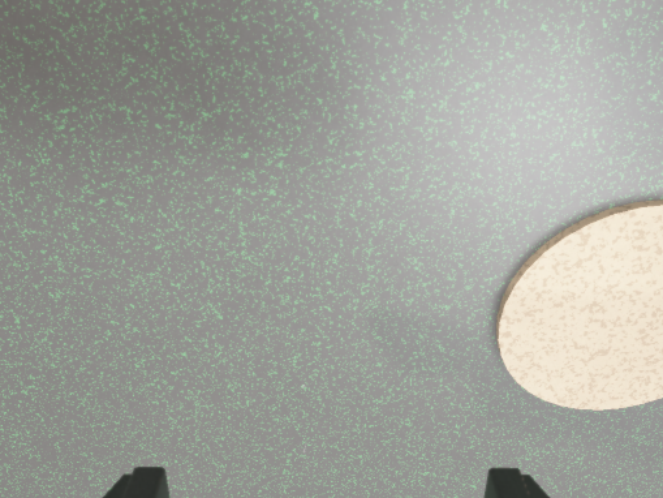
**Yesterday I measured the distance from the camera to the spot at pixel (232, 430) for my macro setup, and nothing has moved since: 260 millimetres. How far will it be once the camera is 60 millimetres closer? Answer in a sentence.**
It works out to 200 millimetres.

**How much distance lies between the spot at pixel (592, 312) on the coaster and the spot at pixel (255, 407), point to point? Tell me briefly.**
146 millimetres

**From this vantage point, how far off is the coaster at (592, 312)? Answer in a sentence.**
The depth is 219 millimetres.

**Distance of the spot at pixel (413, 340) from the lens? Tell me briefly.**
231 millimetres from the camera.

